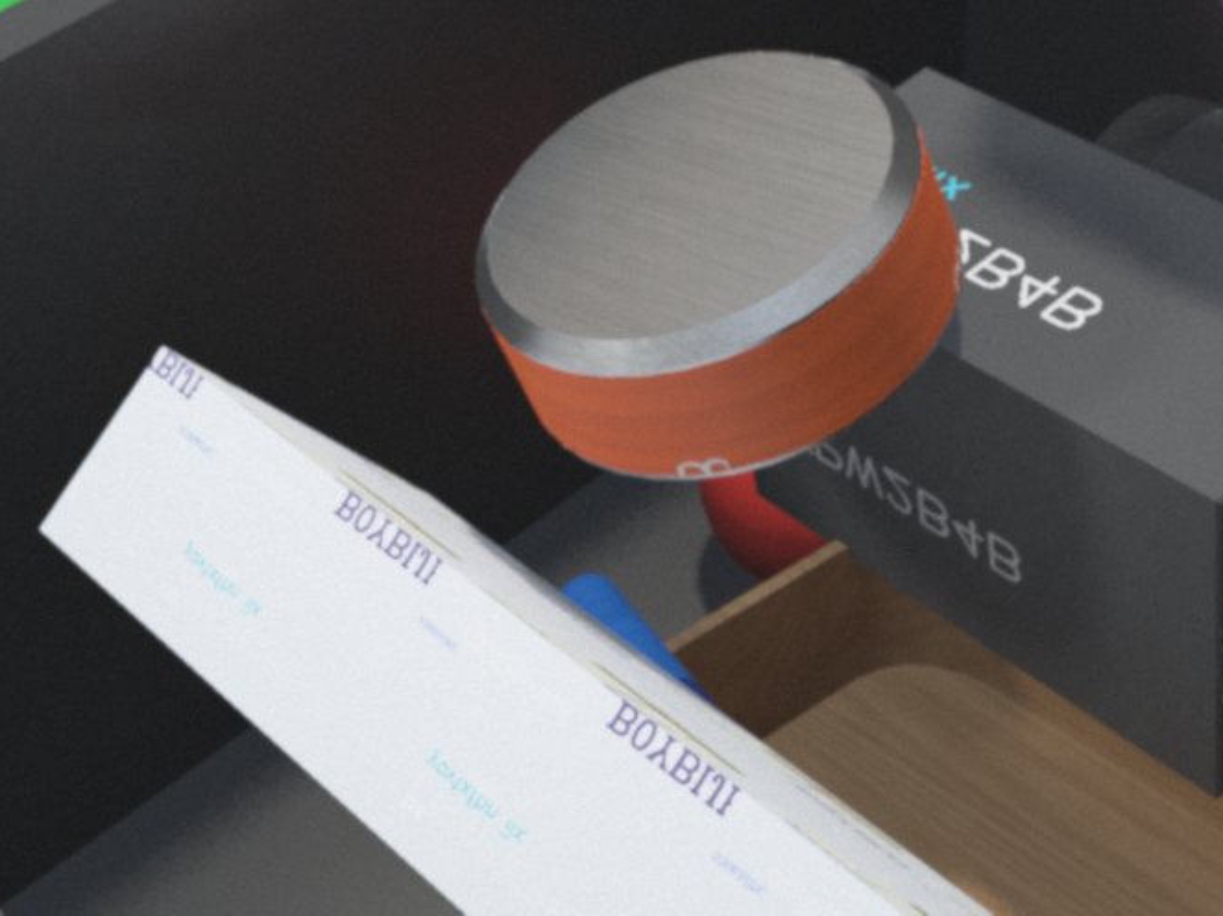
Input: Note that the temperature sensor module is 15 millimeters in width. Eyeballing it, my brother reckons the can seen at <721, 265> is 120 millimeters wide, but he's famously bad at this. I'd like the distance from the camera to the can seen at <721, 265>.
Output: Around 416 millimeters.
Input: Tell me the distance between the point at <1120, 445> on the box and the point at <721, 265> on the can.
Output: Approximately 75 millimeters.
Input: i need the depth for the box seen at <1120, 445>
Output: I'd say 415 millimeters.
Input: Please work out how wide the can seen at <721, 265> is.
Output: Just about 82 millimeters.
